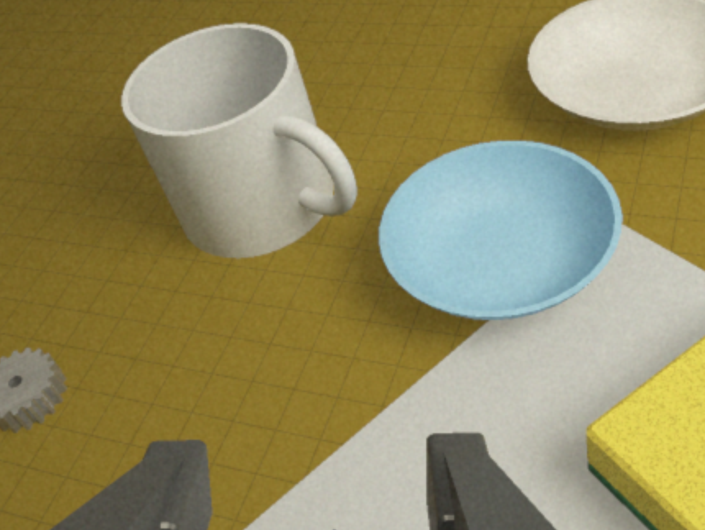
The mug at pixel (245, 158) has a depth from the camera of 16.1 inches.
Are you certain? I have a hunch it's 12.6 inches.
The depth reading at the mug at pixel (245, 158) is 16.1 inches.
